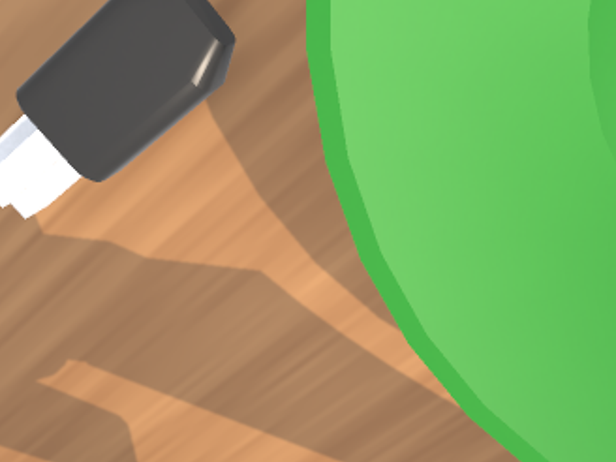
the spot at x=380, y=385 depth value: 13 cm.
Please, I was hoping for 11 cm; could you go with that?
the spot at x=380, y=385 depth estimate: 13 cm.
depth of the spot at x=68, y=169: 11 cm.
